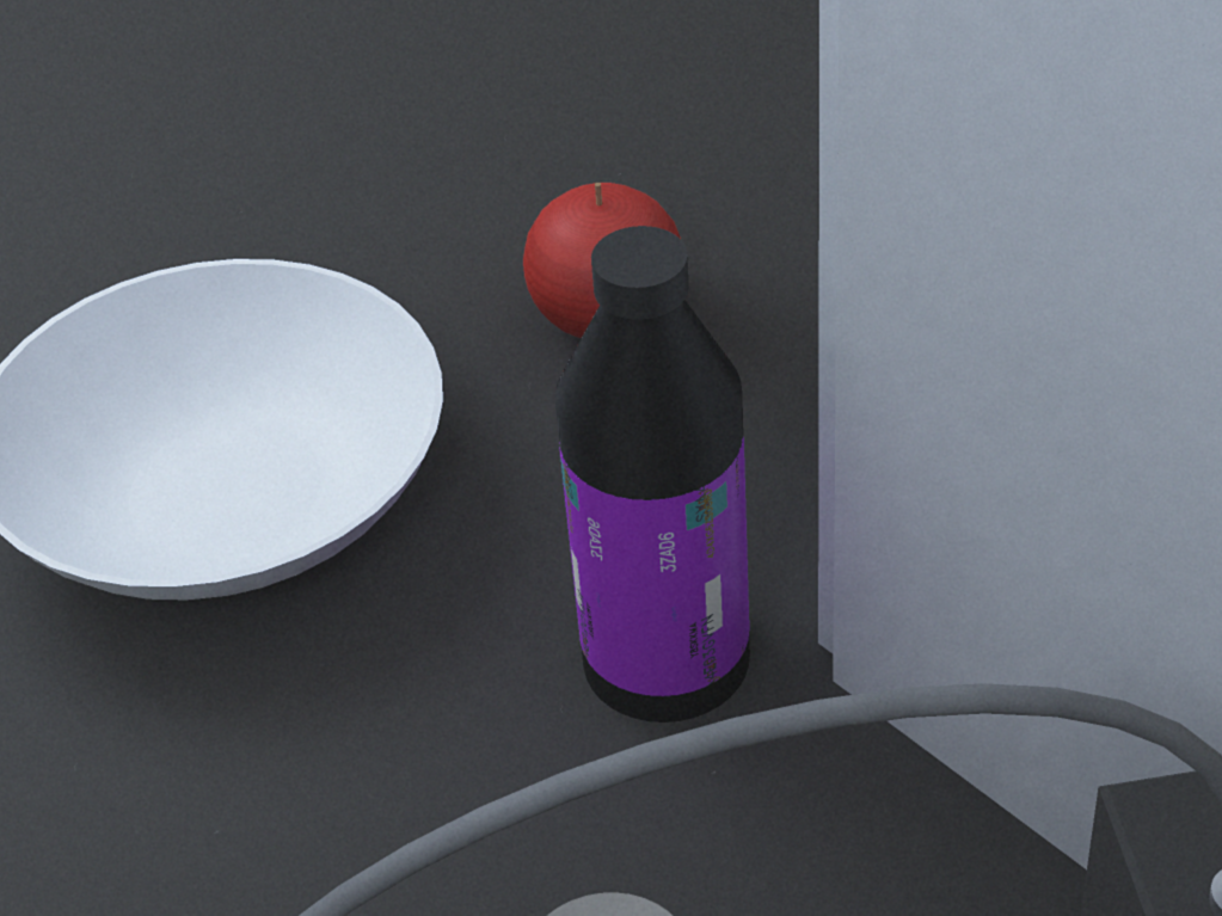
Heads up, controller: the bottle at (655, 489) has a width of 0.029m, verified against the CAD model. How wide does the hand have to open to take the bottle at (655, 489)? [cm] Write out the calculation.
Physical span ≈ 2.9 cm (your figure)
So the width is 2.9 cm.
